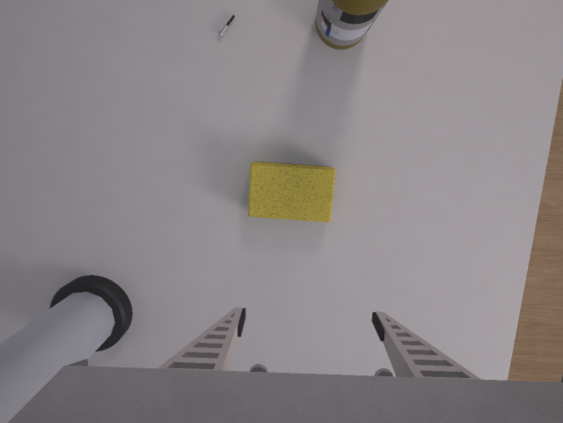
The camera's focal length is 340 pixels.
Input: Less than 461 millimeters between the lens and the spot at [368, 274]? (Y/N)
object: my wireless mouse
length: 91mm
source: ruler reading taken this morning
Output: Y
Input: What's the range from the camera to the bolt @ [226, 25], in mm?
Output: 337
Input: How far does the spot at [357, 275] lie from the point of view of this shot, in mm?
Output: 390
